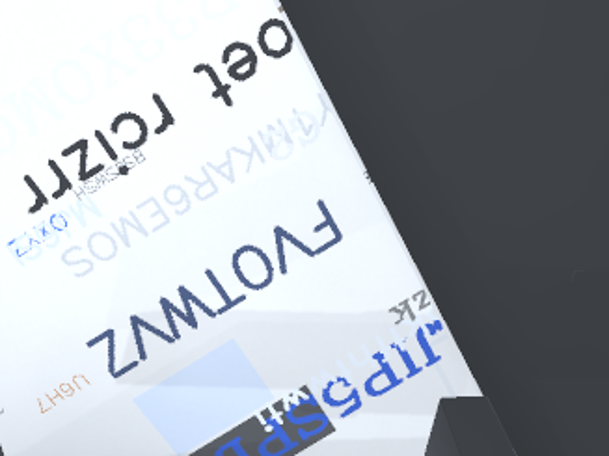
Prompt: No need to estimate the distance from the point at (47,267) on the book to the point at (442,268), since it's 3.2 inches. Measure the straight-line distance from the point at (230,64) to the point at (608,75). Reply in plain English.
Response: In the real scene, the point at (230,64) and the point at (608,75) are separated by 3.1 inches, point to point.

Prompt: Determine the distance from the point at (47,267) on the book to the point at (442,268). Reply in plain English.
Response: Measured point to point, the point at (47,267) on the book and the point at (442,268) are 3.2 inches apart.

